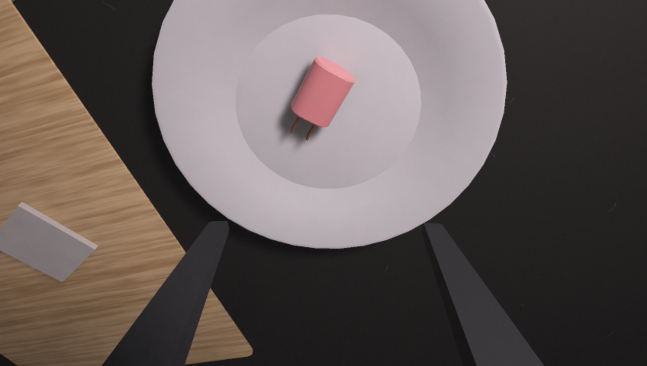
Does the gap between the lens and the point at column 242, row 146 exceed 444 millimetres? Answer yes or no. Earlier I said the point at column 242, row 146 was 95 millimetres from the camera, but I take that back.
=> No
